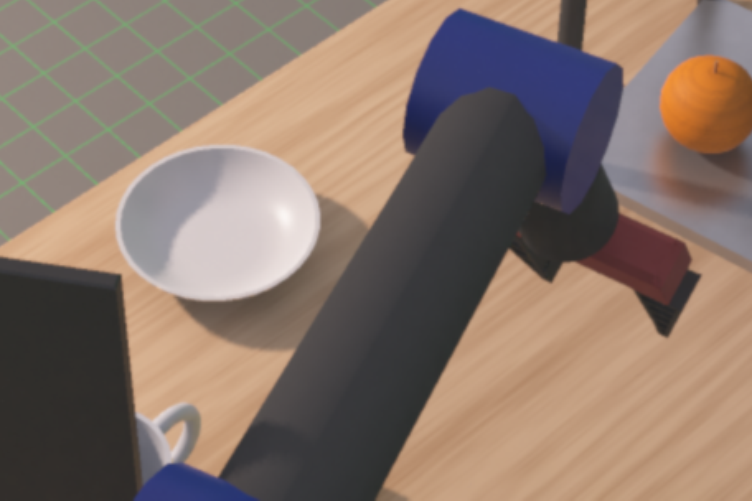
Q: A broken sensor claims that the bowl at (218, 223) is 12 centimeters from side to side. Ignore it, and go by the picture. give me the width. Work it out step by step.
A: Distance from the camera ≈ 150.5 cm
Opposite edges: (116, 223), (319, 223)
Size in pixels = 319 - 116 = 203 px
Focal length ≈ 2380 px
True size = distance from the camera · size in pixels / focal length = 150.5 · 203 / 2380 = 12.8 cm
